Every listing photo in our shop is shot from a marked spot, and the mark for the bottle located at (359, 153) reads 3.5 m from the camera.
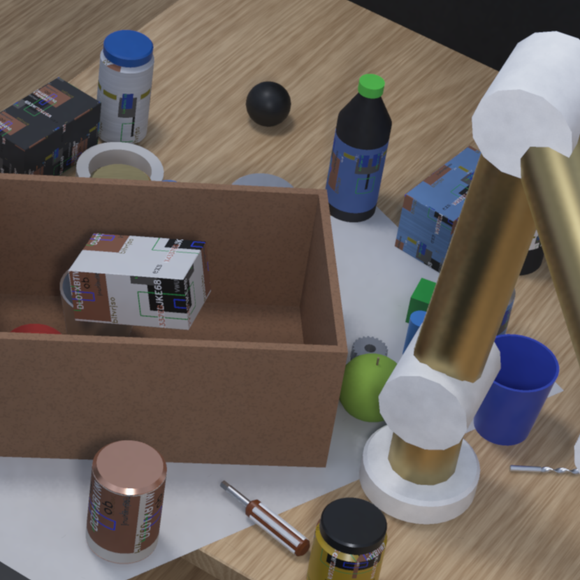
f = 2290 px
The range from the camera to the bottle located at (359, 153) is 3.5 m.
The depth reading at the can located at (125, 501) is 2.9 m.
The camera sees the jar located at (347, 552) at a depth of 2.9 m.
